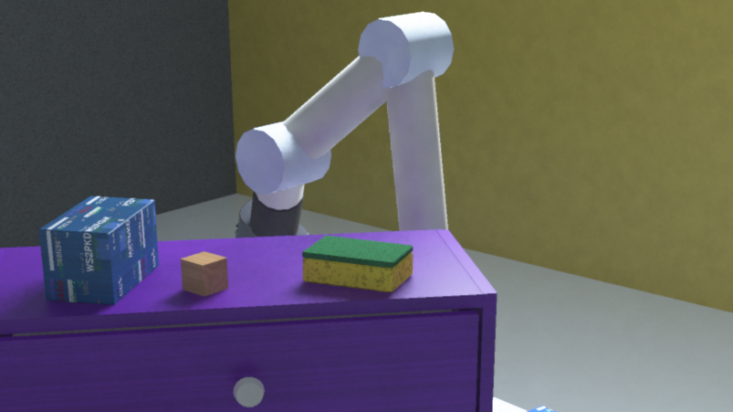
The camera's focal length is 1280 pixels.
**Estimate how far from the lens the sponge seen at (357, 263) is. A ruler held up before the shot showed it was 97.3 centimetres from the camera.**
97.3 centimetres.

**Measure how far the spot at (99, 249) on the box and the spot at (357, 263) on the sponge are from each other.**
Approximately 18.9 centimetres.

